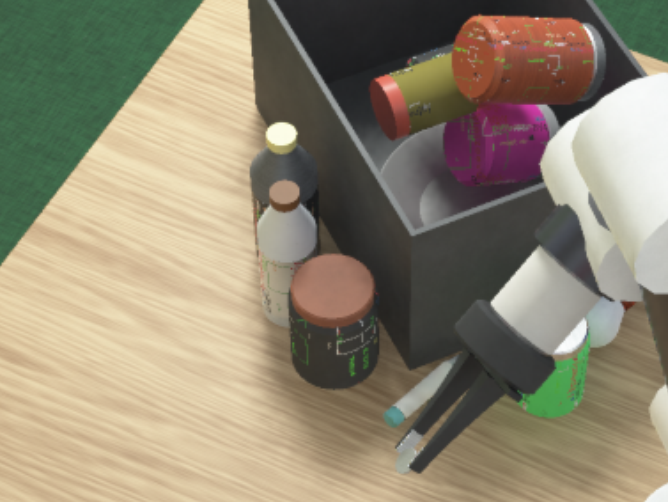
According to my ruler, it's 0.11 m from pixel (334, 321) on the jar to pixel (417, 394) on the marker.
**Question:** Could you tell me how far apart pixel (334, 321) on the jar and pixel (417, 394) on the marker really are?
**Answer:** 0.11 m

